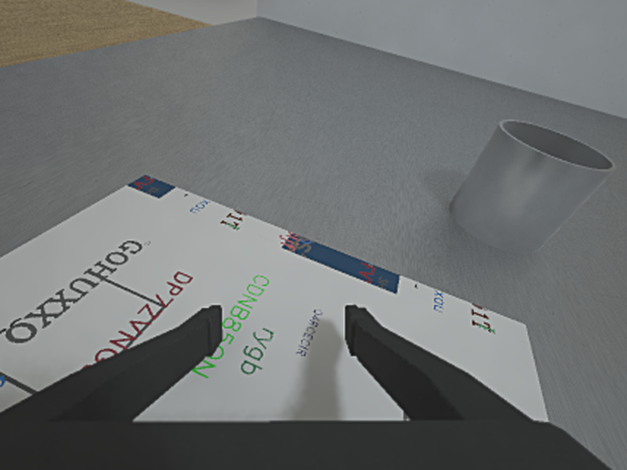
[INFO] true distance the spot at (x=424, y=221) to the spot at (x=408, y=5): 886 millimeters
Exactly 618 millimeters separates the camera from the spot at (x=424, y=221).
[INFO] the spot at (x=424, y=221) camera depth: 618 millimeters
